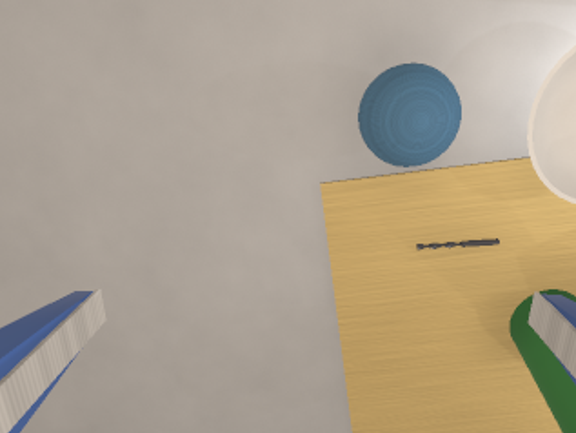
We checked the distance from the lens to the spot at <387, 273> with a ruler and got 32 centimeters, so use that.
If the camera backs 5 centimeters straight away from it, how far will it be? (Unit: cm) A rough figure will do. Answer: 37
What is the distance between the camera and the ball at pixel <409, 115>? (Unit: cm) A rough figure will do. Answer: 22
